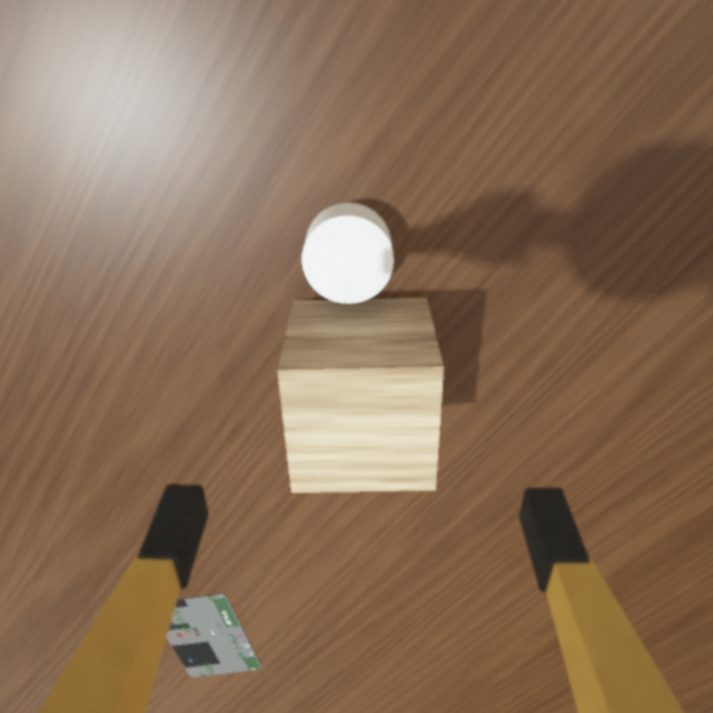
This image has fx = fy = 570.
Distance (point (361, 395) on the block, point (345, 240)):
6.2 centimeters.
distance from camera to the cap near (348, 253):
22.9 centimeters.
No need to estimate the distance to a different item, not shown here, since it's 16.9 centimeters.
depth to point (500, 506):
32.5 centimeters.
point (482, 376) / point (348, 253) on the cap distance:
9.8 centimeters.
